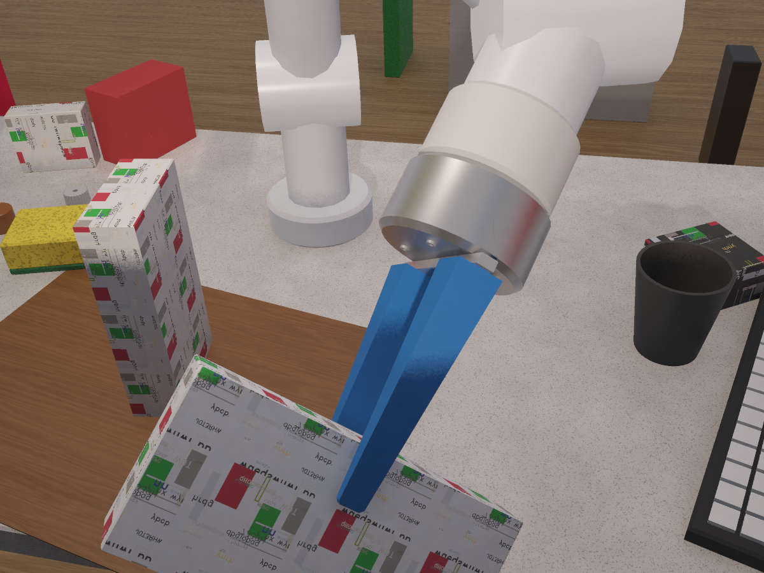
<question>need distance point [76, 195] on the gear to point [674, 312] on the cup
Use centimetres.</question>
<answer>61.6 centimetres</answer>
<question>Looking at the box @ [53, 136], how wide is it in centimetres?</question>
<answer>9 centimetres</answer>
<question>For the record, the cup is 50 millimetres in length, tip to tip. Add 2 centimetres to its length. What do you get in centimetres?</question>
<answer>7 centimetres</answer>
